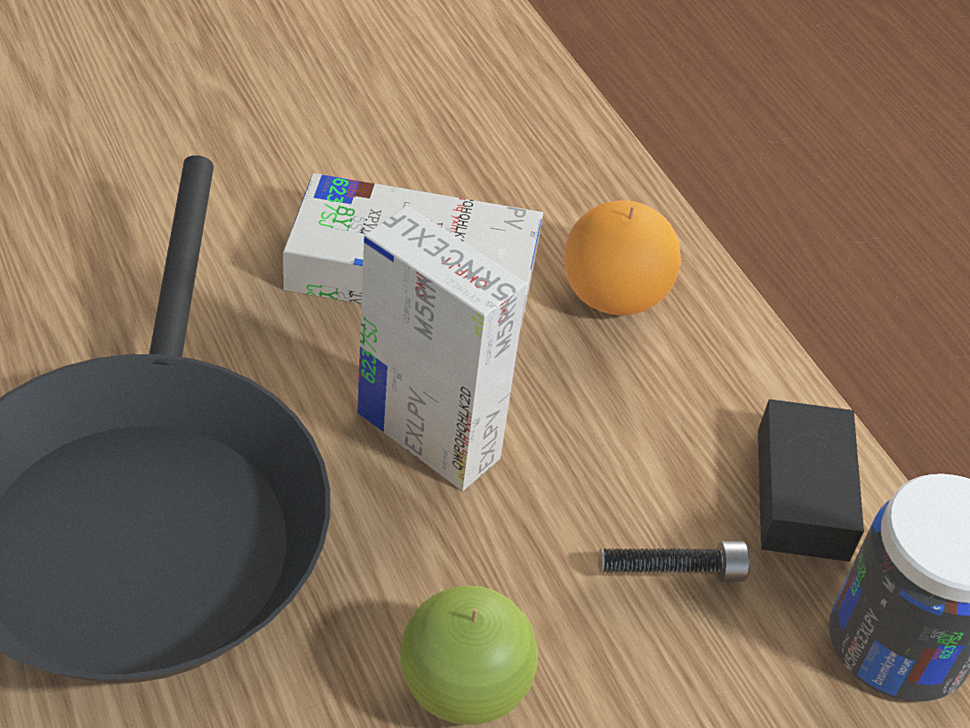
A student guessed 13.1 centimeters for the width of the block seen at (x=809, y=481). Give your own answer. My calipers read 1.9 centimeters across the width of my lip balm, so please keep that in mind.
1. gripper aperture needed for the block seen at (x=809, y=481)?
6.1 centimeters
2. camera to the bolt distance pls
92.1 centimeters
